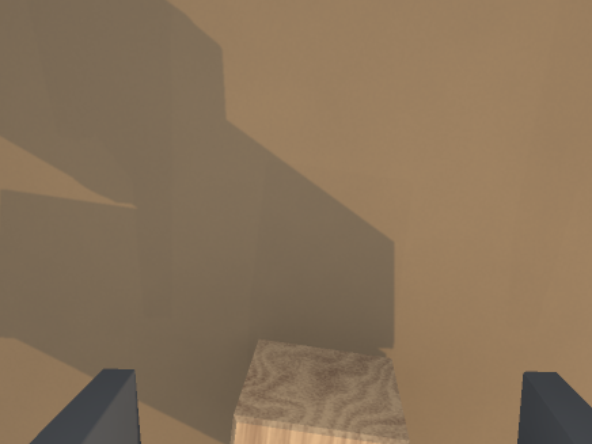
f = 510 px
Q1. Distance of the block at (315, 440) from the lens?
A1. The block at (315, 440) sits about 9 cm away.

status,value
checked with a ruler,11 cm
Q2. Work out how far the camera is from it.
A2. Using the given value, 11 cm.

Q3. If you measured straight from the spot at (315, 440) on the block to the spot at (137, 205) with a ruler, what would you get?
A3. Straight line: 7.6 cm.

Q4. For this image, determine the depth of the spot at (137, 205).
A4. Depth: 14.1 cm.

